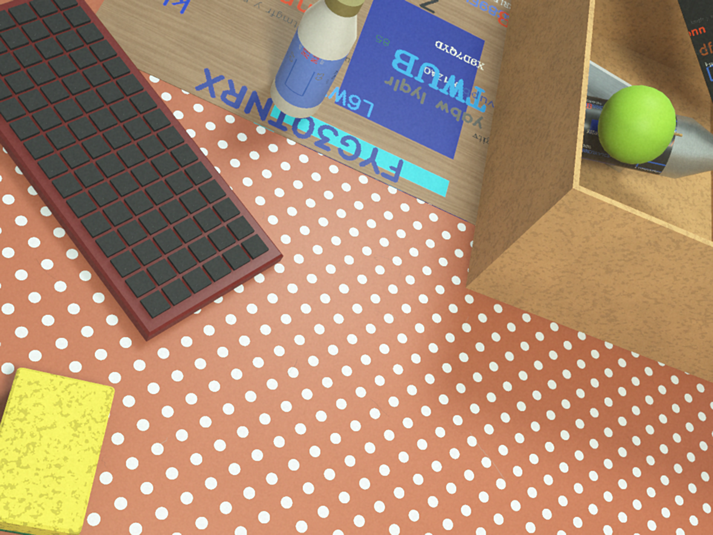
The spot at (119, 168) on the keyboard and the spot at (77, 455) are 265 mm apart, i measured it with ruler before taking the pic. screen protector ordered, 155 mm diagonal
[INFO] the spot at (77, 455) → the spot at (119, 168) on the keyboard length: 265 mm
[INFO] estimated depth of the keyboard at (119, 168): 804 mm
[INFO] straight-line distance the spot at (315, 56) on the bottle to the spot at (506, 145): 228 mm
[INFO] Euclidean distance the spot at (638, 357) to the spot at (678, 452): 103 mm
